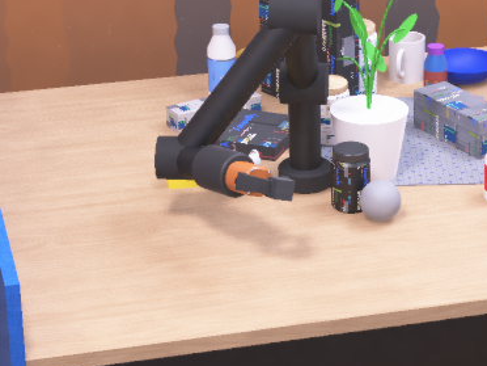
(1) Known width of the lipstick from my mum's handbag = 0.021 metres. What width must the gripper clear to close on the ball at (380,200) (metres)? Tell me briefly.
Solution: 0.06 metres, roughly.
